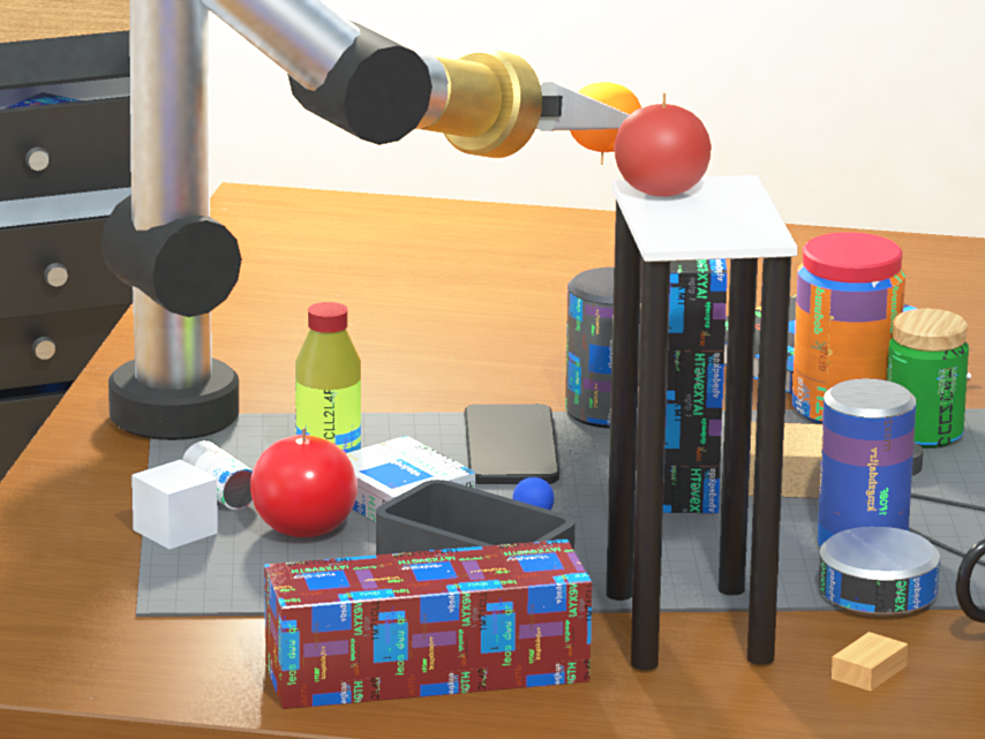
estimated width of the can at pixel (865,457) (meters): 0.06
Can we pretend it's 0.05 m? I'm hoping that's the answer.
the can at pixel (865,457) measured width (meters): 0.06
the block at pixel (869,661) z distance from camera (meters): 2.79
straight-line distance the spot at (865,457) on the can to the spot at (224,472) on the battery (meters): 0.48
